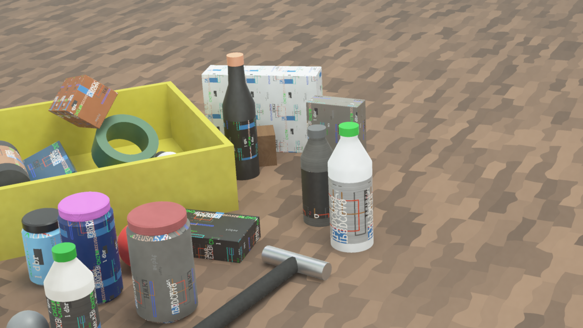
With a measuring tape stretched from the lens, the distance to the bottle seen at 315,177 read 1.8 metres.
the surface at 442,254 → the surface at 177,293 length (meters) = 0.5
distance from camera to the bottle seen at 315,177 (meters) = 1.8
